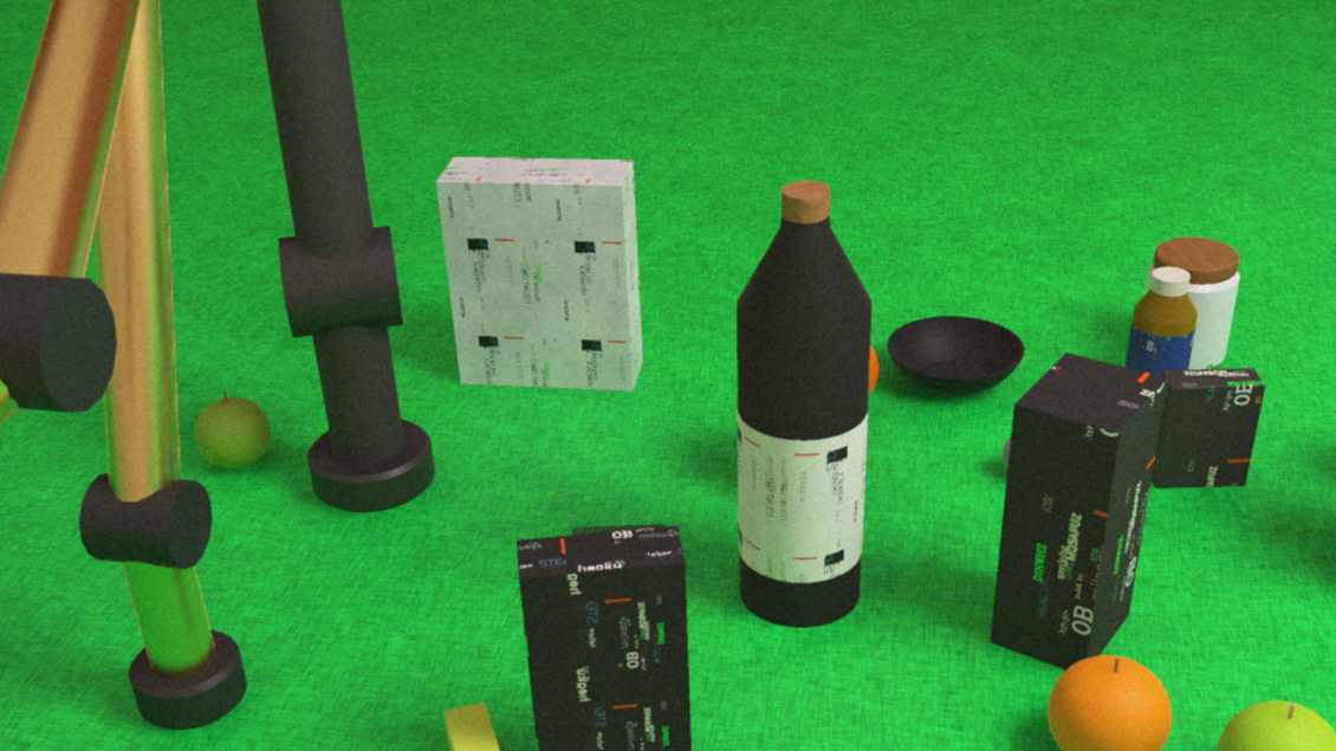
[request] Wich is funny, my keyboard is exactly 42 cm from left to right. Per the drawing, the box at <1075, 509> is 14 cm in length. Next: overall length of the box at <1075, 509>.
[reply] 14 cm
